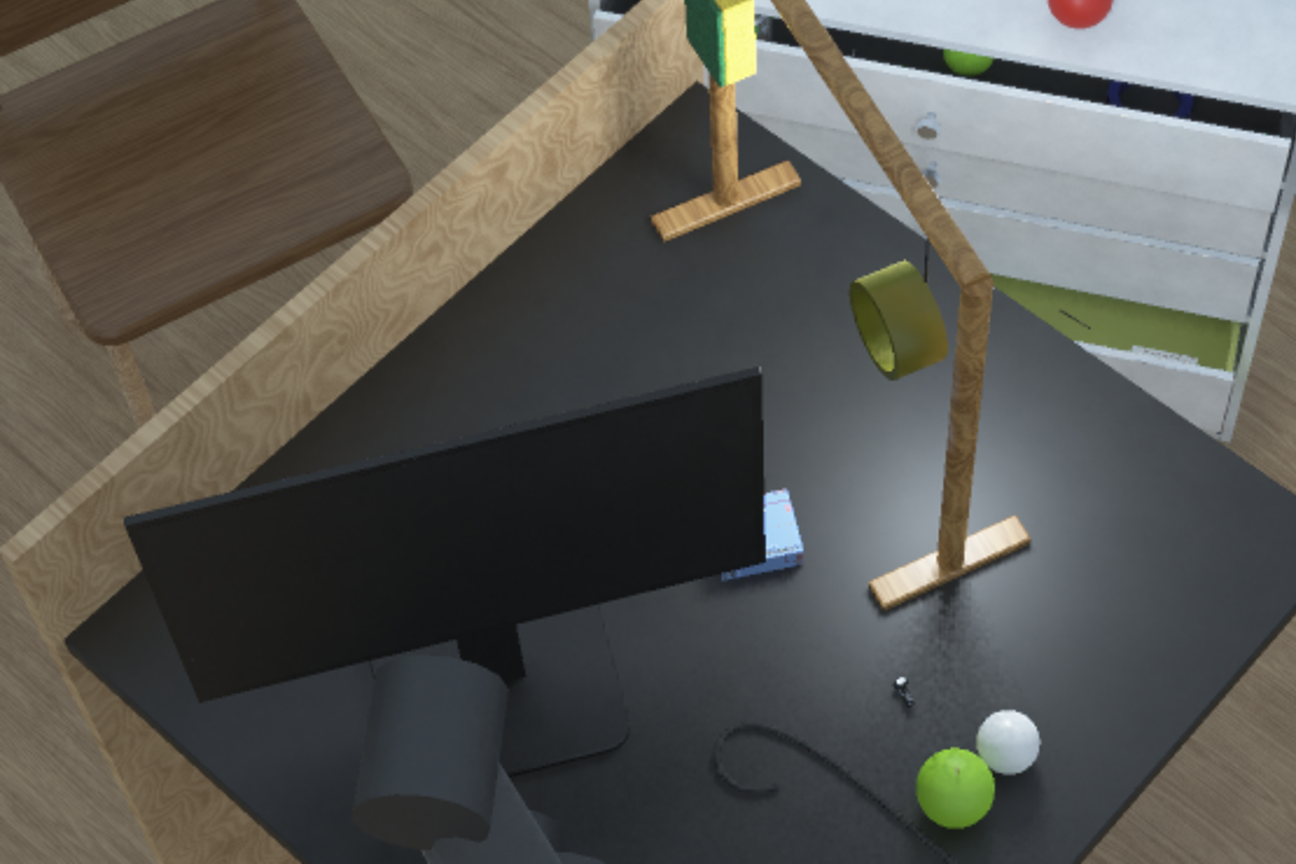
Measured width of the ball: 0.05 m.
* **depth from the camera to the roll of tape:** 2.11 m
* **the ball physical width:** 0.05 m
